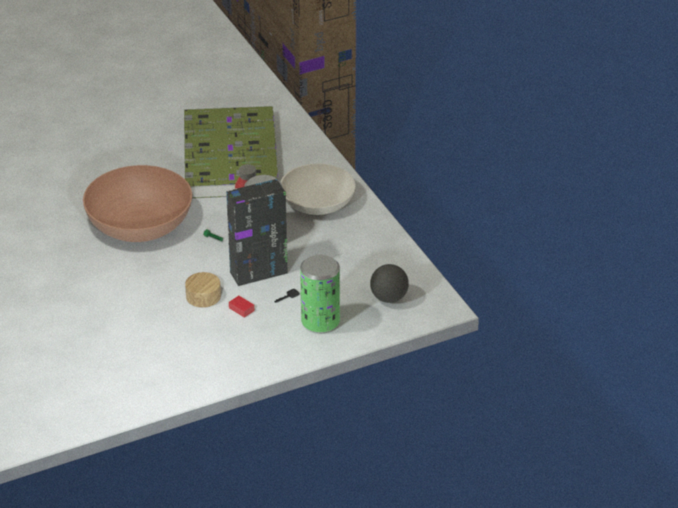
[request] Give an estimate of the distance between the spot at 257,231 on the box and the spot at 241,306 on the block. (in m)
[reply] 0.13
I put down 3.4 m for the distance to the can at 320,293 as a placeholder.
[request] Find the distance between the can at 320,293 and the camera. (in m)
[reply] 3.31
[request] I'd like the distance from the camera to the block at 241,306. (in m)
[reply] 3.4
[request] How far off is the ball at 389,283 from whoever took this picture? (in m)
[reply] 3.39
